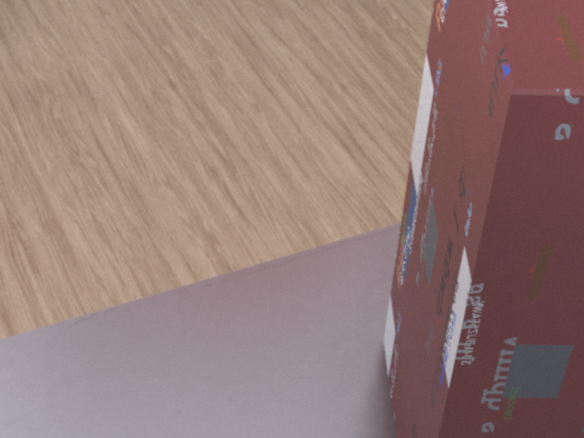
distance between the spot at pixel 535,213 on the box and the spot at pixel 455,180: 0.036 m
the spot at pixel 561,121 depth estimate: 0.244 m
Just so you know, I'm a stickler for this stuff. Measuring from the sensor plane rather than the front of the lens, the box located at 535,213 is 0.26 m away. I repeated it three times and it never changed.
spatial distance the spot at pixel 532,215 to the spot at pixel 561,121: 0.024 m
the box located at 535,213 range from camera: 0.26 m
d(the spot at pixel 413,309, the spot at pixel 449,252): 0.055 m
